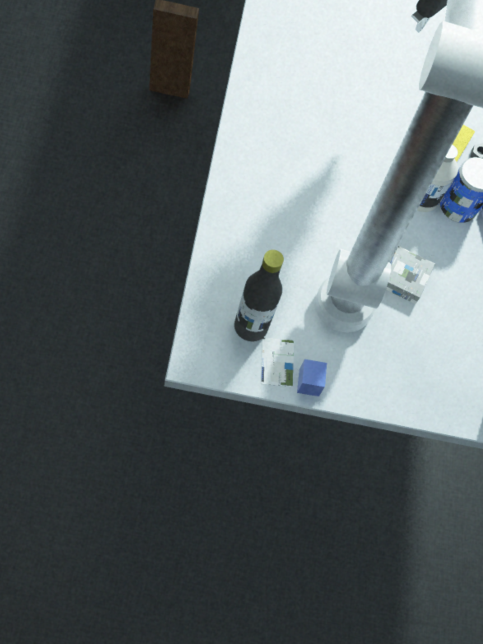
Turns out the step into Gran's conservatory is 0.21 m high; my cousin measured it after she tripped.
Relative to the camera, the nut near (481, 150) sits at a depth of 1.69 m.
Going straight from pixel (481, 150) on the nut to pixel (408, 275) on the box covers 0.35 m.
